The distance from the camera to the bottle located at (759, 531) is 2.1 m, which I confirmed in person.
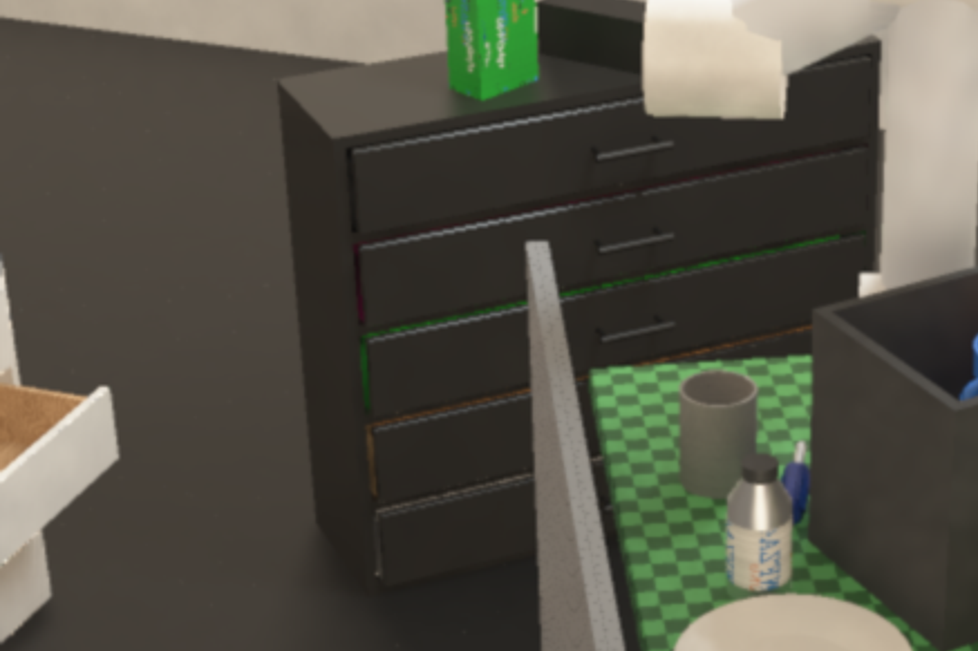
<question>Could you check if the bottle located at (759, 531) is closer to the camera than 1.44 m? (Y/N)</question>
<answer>N</answer>
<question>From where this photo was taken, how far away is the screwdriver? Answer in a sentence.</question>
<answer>The distance between the lens and the screwdriver is 2.26 m.</answer>
